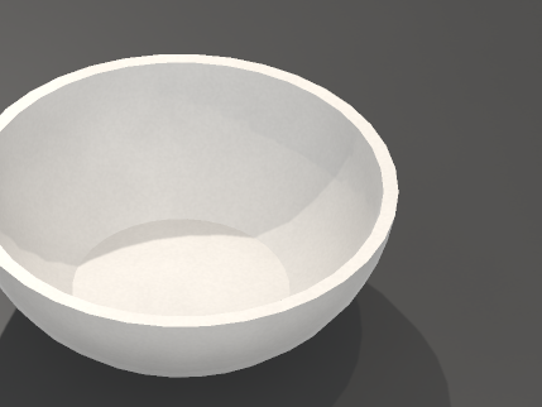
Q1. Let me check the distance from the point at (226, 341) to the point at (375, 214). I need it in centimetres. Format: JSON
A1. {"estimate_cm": 5}

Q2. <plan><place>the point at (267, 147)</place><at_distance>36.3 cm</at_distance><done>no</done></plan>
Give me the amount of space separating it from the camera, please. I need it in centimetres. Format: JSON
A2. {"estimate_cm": 59.7}

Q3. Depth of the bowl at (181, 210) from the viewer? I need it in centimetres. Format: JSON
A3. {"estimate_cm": 59.9}

